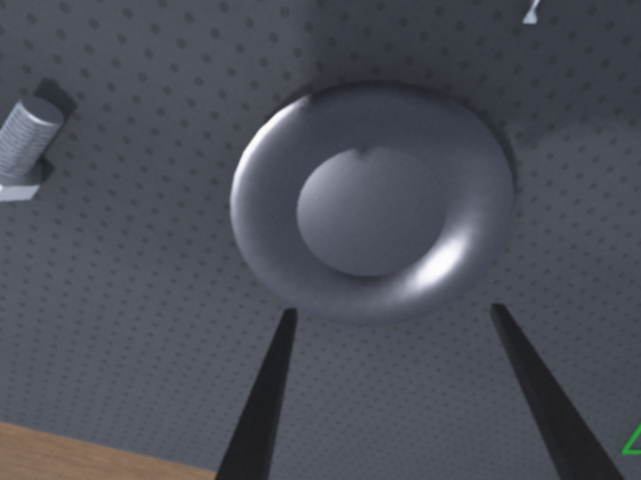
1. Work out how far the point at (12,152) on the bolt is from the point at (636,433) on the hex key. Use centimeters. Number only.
47.6
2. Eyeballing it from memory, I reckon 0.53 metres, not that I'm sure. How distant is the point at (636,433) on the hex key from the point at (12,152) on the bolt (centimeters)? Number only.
47.6
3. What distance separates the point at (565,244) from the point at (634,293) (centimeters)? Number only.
6.9
